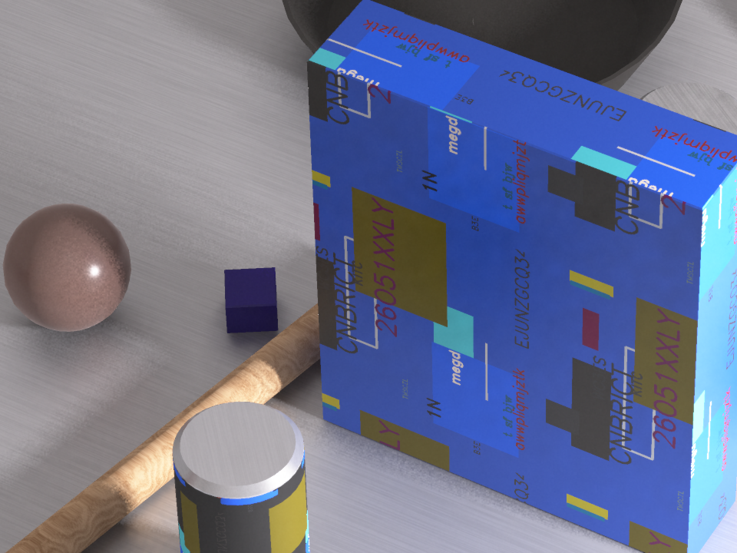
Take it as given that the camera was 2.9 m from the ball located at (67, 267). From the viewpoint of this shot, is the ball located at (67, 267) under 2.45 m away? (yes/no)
no

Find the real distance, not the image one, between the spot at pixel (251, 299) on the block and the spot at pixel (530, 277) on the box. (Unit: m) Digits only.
0.33

